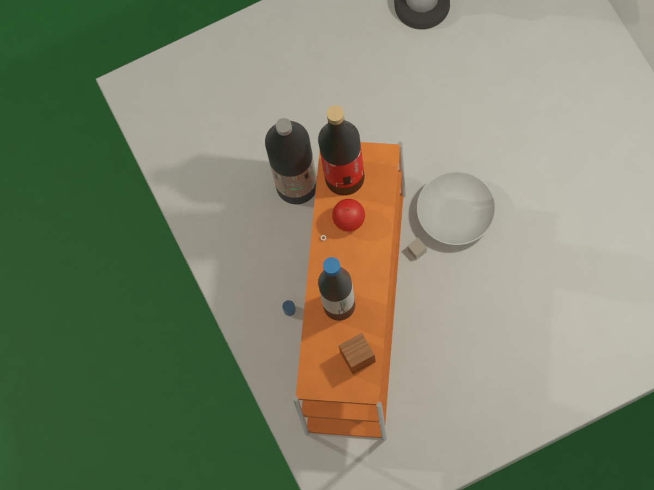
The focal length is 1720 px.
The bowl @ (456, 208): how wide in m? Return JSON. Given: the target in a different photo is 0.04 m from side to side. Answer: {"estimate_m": 0.16}
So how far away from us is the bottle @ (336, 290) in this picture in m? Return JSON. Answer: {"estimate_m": 3.04}
